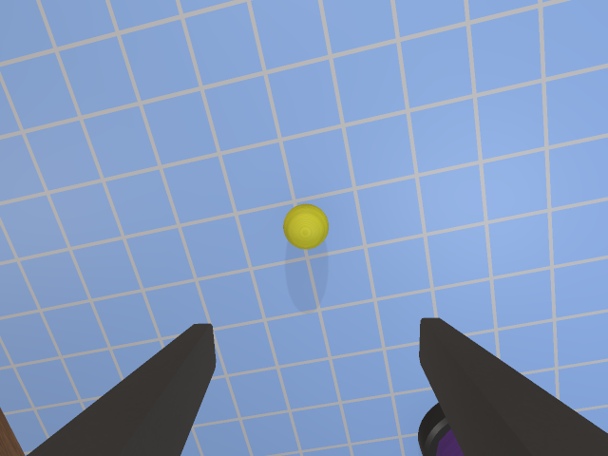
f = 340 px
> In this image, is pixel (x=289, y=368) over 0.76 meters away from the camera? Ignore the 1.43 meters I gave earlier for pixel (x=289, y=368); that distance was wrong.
no
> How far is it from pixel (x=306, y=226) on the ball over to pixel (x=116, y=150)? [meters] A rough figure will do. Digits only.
0.16
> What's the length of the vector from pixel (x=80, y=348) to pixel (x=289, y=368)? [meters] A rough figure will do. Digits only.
0.18
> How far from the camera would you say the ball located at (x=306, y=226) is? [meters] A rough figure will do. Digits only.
0.23
